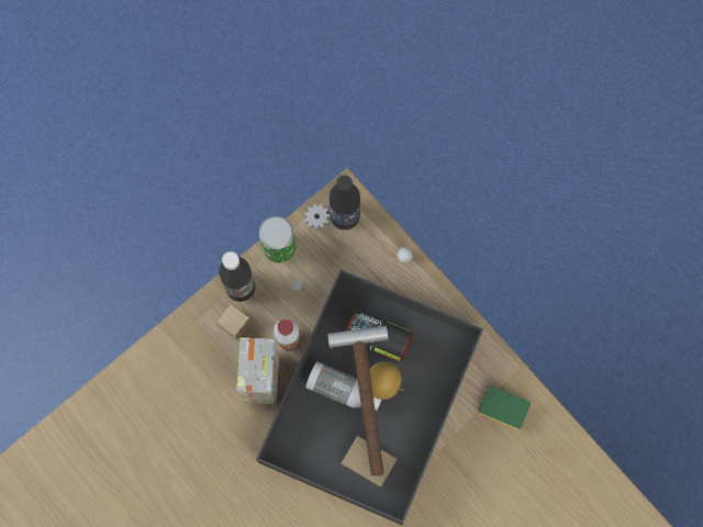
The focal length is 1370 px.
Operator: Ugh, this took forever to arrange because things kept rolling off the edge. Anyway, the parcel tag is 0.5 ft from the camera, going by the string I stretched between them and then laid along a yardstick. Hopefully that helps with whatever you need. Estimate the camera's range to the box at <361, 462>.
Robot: 8.6 ft
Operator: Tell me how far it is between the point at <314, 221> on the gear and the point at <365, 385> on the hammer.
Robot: 1.2 ft
